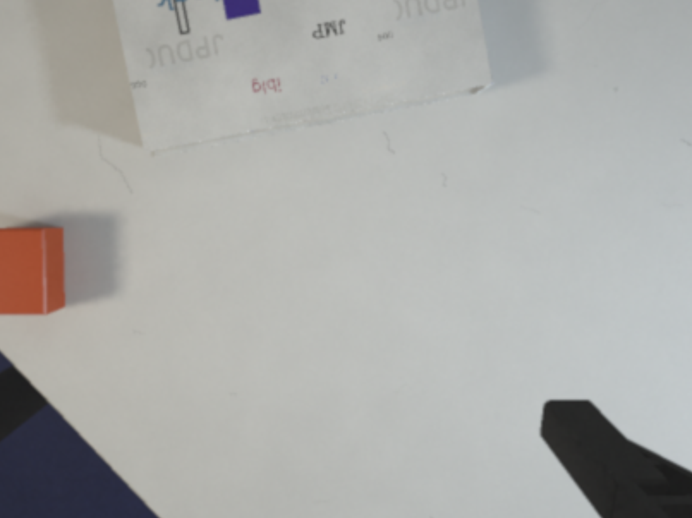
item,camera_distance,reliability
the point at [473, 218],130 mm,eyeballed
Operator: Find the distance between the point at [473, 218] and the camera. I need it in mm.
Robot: 296 mm
